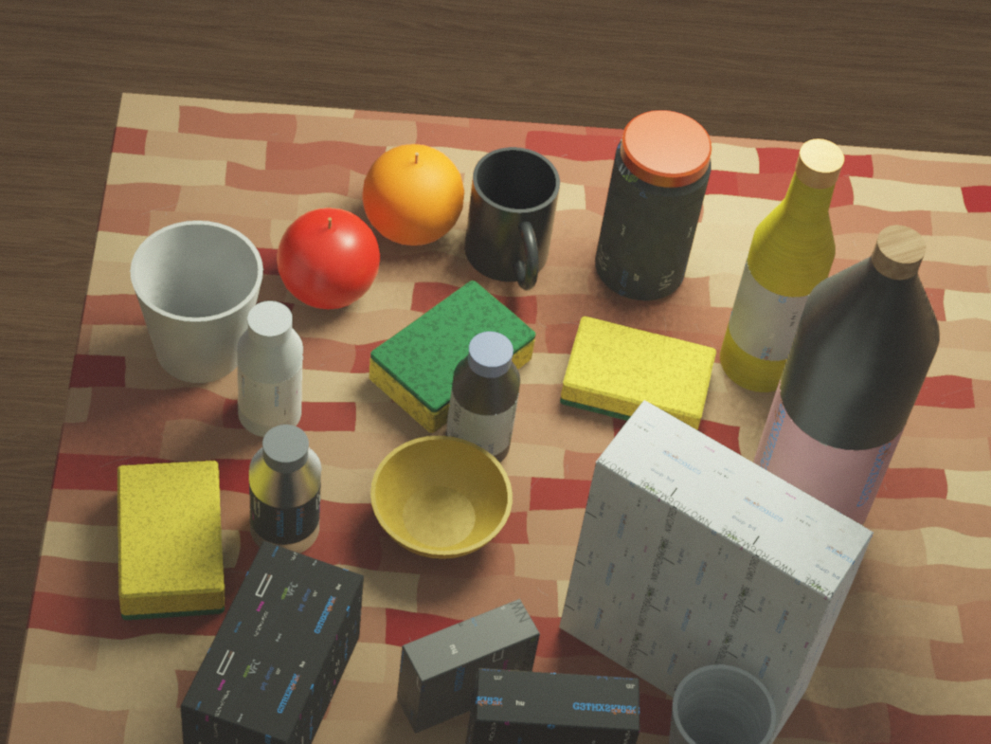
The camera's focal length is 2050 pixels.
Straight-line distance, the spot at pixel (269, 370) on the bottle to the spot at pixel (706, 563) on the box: 0.35 m.
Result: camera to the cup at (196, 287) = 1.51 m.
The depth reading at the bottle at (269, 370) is 1.41 m.
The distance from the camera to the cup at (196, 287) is 1.51 m.
